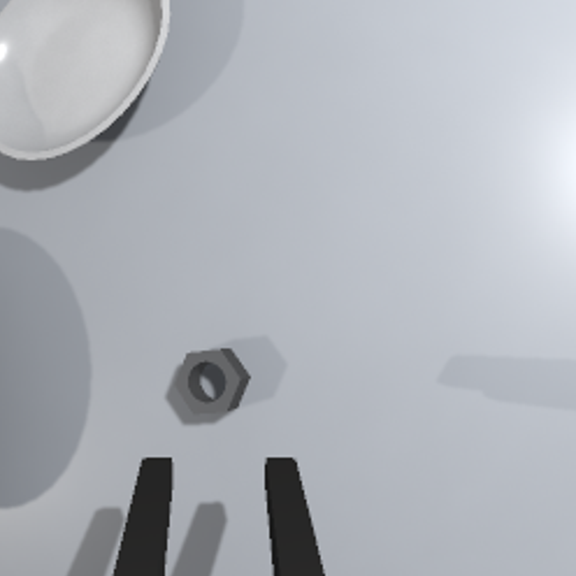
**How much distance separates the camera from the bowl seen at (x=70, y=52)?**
That's 7.8 inches.

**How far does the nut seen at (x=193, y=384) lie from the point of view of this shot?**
I'd say 6.7 inches.

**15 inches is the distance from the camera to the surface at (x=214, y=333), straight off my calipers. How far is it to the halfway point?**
That would be 7.5 inches.

